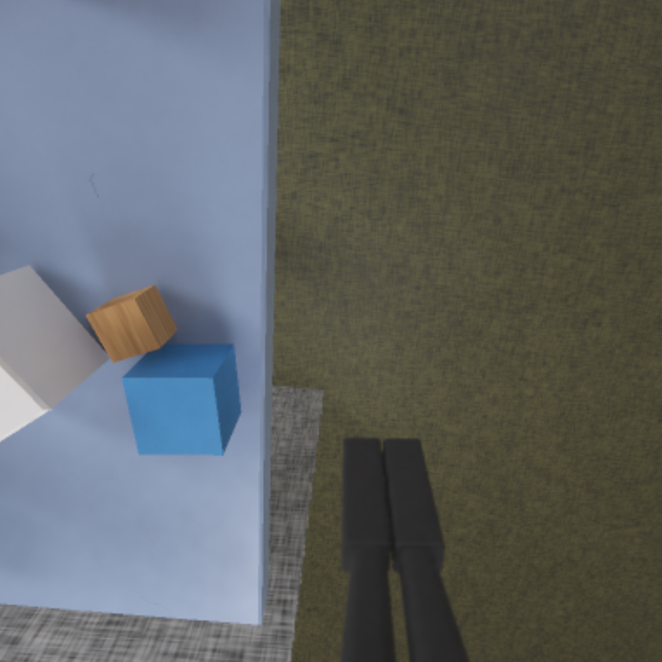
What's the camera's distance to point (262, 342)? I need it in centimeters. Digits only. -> 23.2
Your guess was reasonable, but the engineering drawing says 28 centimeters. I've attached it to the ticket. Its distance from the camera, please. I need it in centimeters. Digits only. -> 28
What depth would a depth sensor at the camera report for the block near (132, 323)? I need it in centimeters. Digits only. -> 24.8
